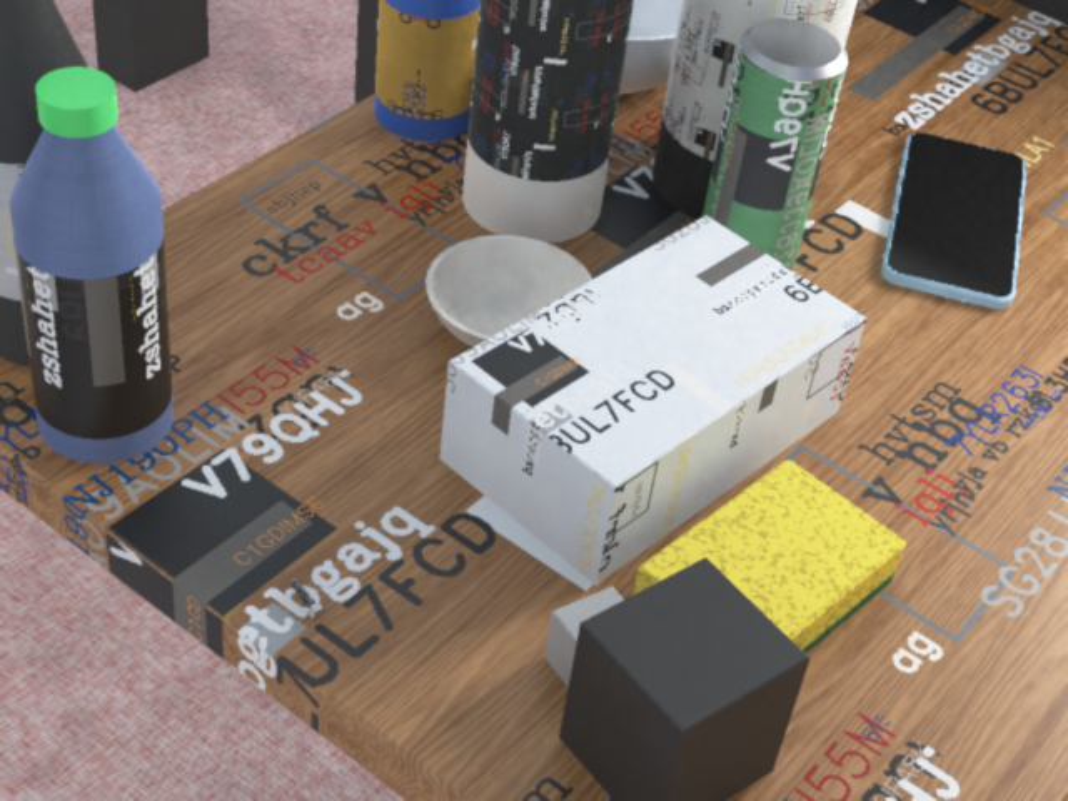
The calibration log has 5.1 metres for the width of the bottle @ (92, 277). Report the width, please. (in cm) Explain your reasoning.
5.1 metres can't be right, so I'll go by the picture.
Depth ≈ 70.5 cm
Edges: (17, 270), (164, 260)
Apparent size = √((164 - 17)² + (270 - 260)²) = 147 px
Focal length ≈ 1710 px
Real size = depth · apparent size / focal length = 70.5 · 147 / 1710 = 6.1 cm
